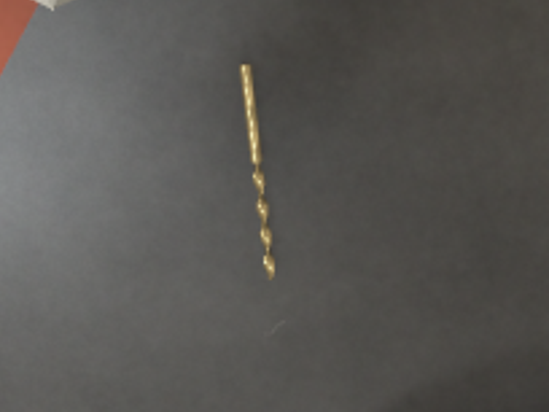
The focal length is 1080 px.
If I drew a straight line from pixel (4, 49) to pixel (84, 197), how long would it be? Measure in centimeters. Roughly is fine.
4
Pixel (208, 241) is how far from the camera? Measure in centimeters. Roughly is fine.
29
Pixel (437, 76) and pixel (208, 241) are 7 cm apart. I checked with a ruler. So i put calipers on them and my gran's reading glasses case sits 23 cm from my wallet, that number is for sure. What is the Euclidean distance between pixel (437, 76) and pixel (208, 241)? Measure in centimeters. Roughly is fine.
7
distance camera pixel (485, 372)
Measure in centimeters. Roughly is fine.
28
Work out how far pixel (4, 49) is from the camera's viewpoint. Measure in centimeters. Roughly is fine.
26
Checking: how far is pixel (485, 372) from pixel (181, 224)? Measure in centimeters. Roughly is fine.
9
